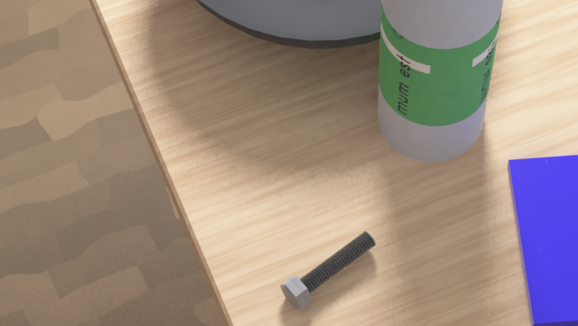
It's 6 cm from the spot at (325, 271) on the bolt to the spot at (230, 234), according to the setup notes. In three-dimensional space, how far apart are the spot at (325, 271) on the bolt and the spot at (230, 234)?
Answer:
6 cm
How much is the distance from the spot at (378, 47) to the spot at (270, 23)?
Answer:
around 6.4 cm
